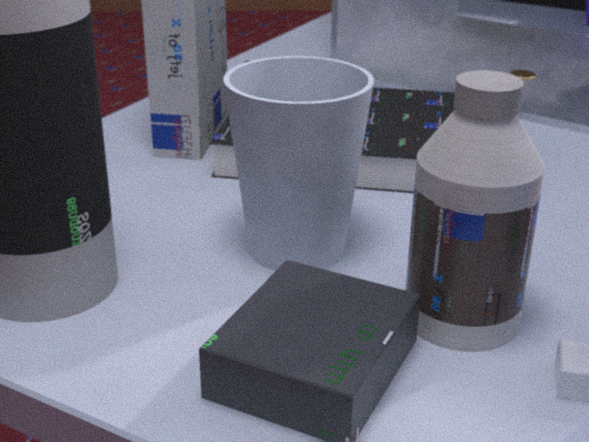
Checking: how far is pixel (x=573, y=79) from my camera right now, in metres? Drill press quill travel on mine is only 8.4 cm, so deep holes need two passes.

about 0.771 m

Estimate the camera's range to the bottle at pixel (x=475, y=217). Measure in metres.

about 0.378 m

